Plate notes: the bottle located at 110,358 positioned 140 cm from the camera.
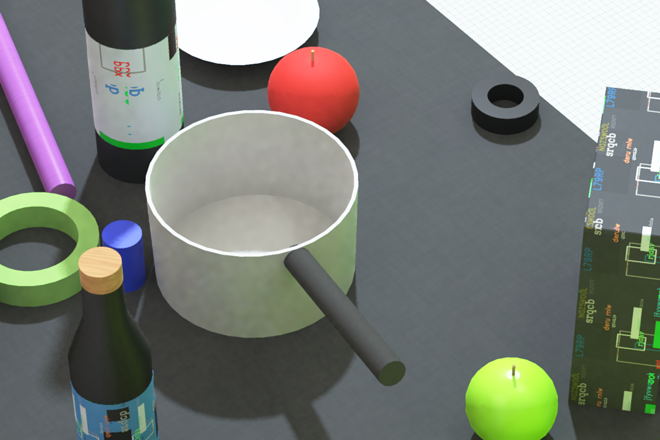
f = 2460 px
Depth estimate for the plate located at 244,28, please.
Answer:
The depth is 180 cm.
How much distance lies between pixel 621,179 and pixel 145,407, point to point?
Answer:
It comes to 31 cm.
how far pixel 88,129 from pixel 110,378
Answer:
36 cm
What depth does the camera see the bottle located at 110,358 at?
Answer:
The camera is 140 cm from the bottle located at 110,358.
